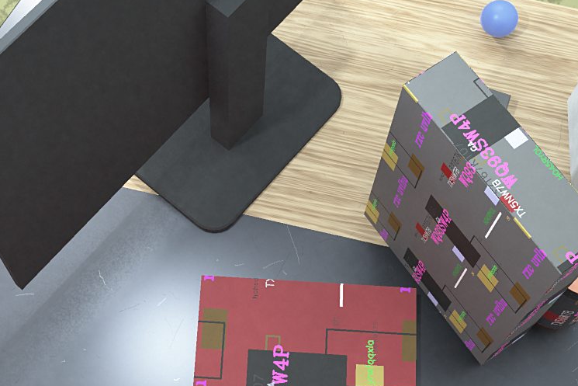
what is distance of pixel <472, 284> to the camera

1018 millimetres

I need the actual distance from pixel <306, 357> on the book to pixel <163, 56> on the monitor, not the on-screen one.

337 millimetres

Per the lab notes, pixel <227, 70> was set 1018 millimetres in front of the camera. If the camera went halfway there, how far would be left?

509 millimetres

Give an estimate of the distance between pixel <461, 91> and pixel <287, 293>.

315 millimetres

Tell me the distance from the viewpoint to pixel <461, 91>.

904 millimetres

